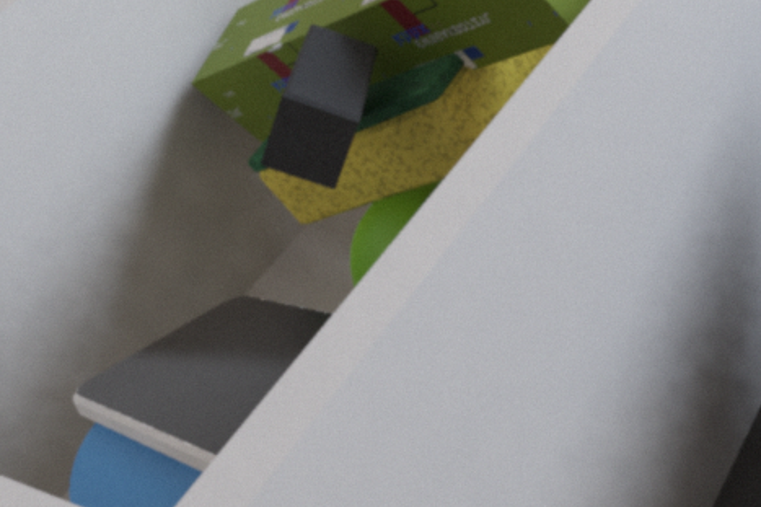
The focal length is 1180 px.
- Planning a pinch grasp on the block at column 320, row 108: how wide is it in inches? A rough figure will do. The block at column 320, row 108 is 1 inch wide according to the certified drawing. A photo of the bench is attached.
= 1
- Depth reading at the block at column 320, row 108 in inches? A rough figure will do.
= 15
